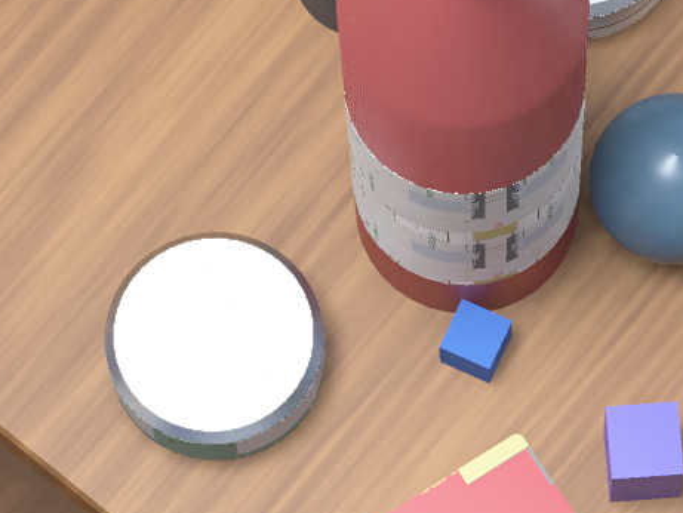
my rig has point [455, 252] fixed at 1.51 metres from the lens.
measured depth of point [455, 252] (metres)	1.51
